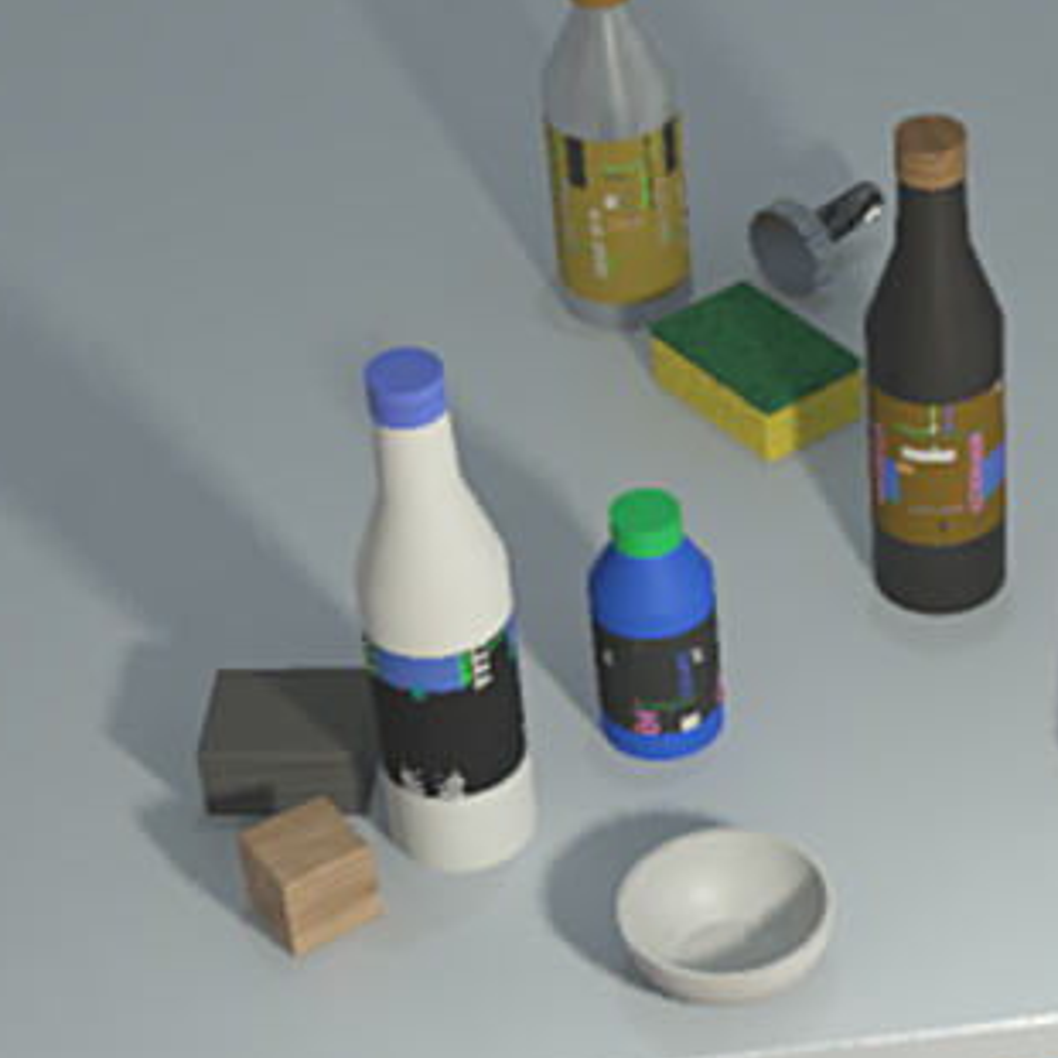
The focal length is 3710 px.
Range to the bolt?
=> 180 cm
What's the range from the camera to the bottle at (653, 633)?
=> 152 cm
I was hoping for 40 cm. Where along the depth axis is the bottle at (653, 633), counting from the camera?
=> 152 cm
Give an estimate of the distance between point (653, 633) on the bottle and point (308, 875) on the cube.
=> 17 cm
